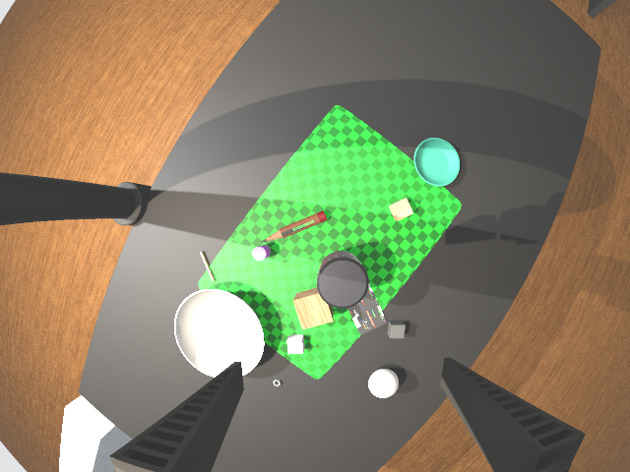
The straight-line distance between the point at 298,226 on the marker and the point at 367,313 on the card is 20 centimetres.
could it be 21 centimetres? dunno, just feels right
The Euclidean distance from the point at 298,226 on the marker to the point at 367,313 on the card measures 20 centimetres.
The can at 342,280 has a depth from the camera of 42 centimetres.
